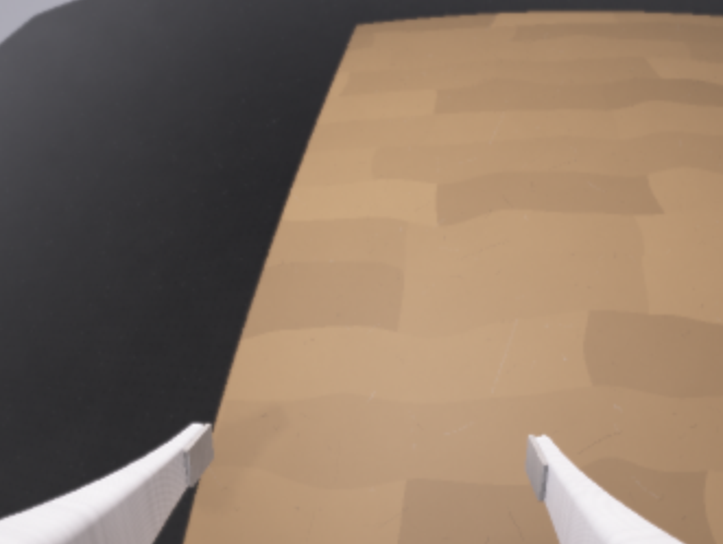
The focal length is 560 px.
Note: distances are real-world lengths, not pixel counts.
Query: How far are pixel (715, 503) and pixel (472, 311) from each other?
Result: 18.4 cm
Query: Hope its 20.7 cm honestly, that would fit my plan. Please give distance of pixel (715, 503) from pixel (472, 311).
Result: 18.4 cm
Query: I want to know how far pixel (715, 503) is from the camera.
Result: 22.8 cm
